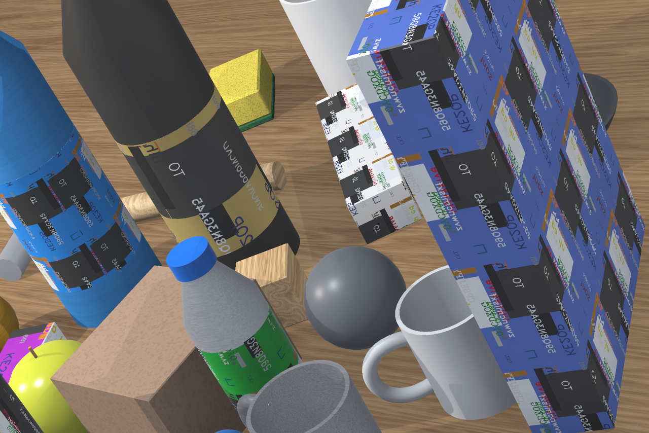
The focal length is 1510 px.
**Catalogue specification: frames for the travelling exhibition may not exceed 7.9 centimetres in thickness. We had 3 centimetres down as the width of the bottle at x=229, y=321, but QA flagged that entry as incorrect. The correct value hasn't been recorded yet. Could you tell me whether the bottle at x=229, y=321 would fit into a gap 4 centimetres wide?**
Nope.

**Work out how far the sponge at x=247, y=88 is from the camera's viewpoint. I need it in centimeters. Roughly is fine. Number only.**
142

